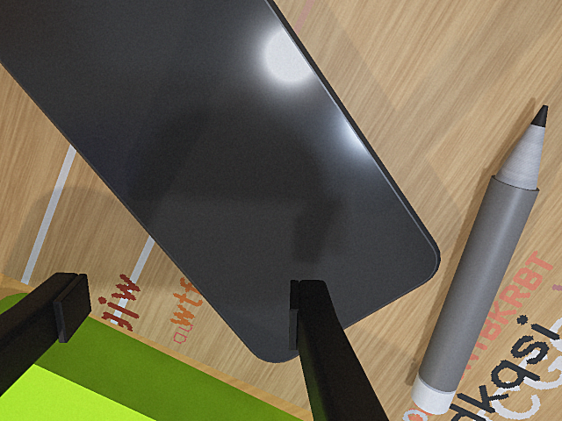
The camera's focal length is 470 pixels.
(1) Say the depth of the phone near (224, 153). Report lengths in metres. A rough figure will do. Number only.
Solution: 0.15
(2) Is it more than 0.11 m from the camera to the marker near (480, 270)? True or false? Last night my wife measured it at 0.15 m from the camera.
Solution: True
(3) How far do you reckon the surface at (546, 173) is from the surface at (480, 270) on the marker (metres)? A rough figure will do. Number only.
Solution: 0.04
